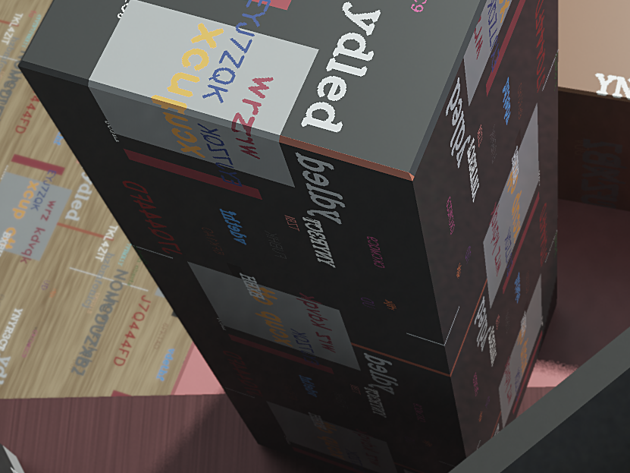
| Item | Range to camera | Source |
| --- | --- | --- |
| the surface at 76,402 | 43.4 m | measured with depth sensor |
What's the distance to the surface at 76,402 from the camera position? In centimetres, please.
Roughly 43.4 centimeters. The 43.4 m figure must have the wrong number or unit.

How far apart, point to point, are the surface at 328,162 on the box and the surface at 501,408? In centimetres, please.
approximately 17.3 centimeters

